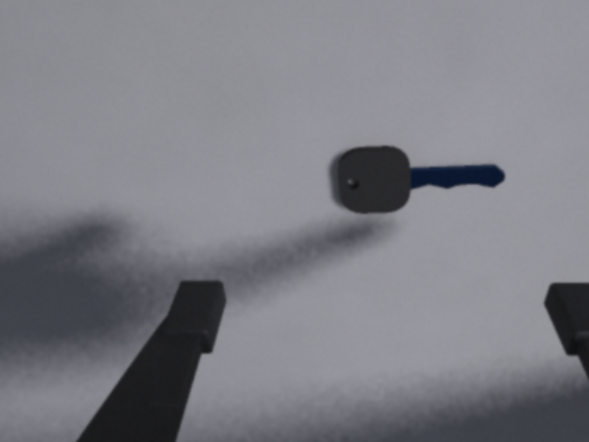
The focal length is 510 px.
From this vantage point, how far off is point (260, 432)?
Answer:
0.26 metres
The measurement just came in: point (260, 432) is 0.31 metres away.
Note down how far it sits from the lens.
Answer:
0.31 metres
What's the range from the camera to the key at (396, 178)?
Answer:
0.19 metres
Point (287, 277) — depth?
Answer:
0.23 metres
